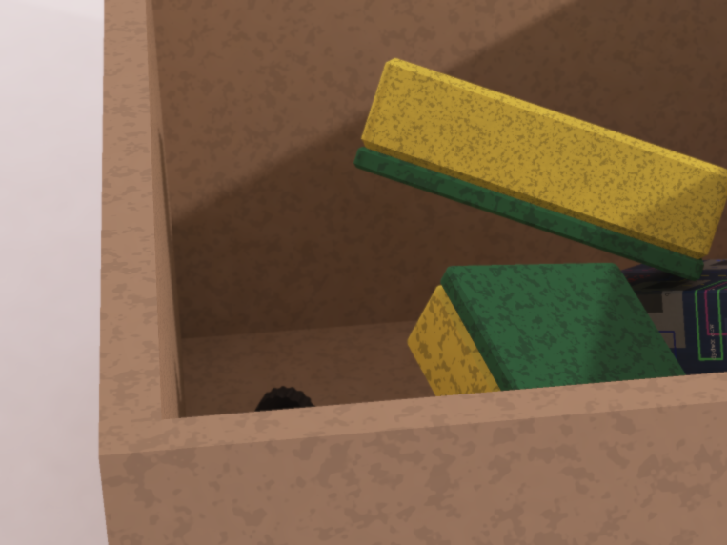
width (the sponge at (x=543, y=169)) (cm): 3.2
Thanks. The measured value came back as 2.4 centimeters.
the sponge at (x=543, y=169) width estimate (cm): 2.4
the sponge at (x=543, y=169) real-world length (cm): 7.6
